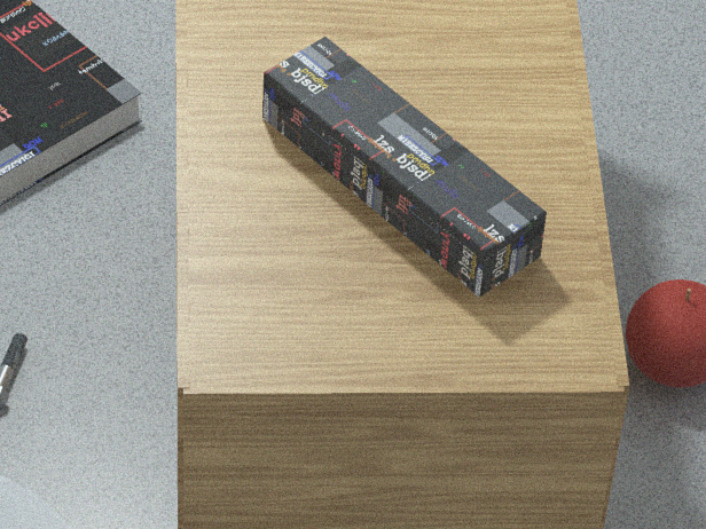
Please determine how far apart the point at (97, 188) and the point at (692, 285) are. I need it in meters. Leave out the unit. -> 0.42
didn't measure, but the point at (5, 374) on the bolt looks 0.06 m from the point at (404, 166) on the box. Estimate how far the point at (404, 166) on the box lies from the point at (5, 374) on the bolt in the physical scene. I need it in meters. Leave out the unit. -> 0.43
